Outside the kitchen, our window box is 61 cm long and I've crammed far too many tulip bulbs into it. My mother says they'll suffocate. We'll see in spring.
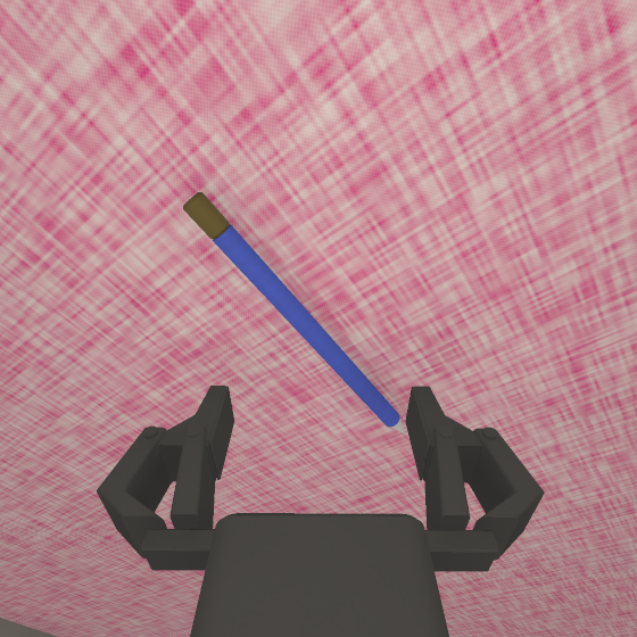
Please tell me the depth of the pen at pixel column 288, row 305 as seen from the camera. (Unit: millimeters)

148 millimeters

